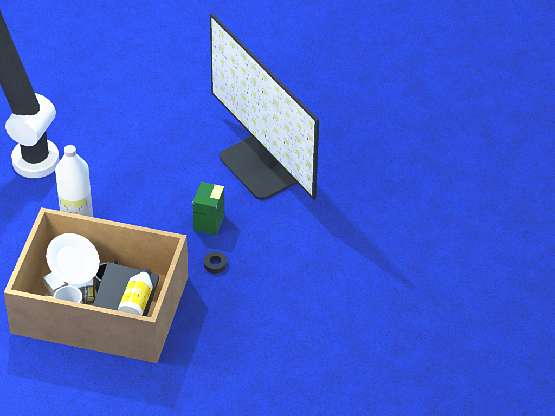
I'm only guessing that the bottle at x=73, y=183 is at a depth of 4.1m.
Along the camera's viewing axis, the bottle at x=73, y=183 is 4.95m out.
